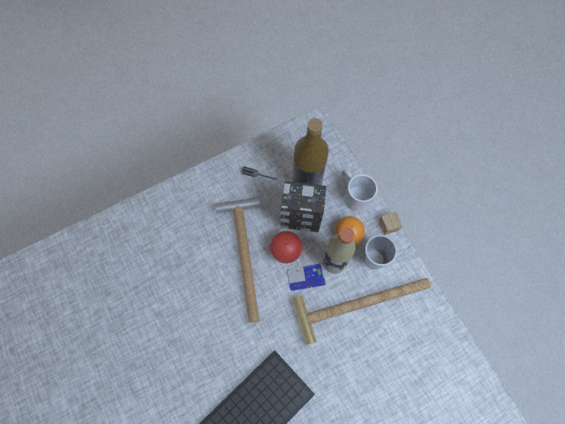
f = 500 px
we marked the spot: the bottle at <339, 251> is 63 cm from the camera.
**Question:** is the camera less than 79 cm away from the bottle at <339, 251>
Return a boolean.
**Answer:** true

